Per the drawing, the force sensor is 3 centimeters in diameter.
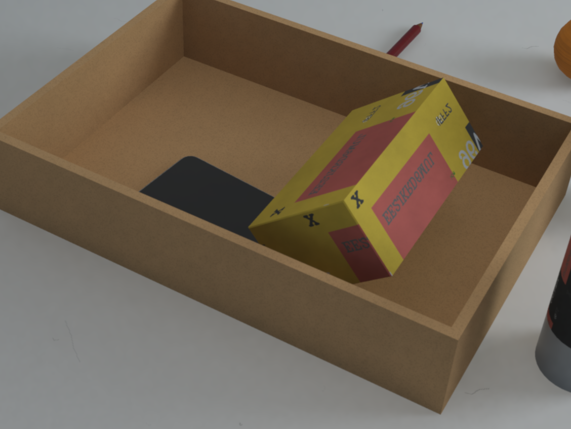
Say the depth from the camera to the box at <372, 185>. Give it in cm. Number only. 70
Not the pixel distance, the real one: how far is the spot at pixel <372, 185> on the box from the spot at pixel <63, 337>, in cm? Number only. 24
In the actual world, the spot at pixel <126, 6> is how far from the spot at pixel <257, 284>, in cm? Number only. 45
